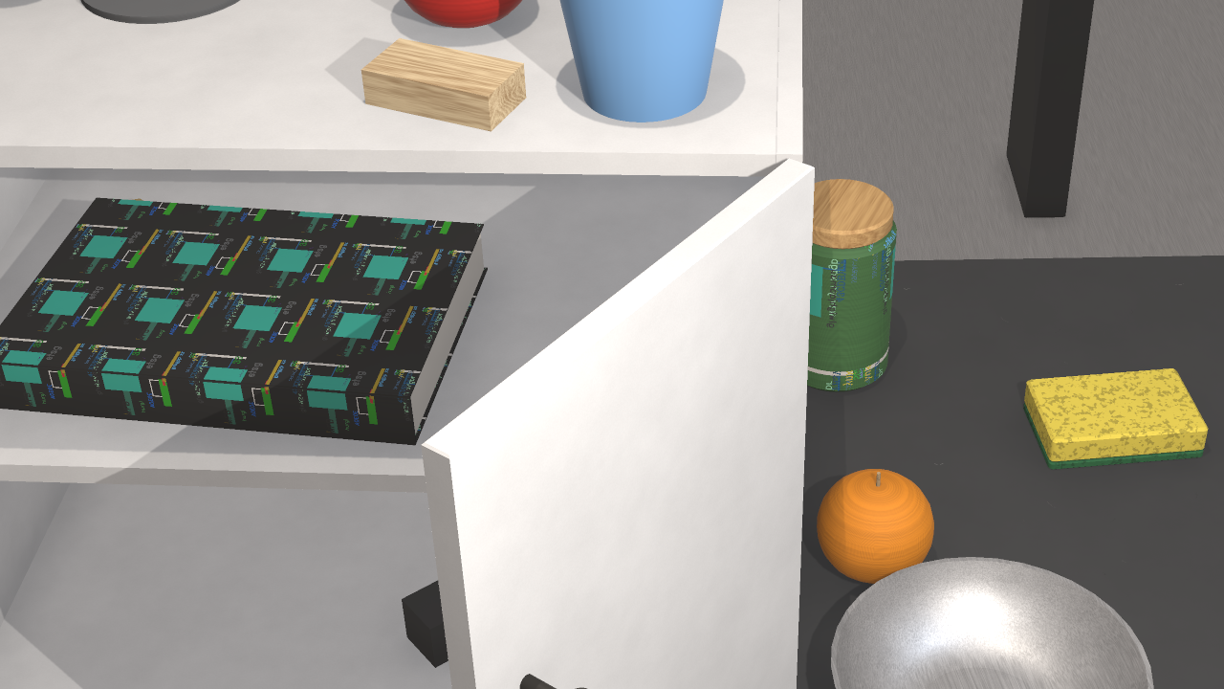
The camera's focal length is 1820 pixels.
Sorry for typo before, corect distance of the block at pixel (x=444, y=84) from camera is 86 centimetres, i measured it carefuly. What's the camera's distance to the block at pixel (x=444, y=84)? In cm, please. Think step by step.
Distance from the camera = 86.0 cm (as stated)
No estimate is needed, so the answer is 86.0 cm.
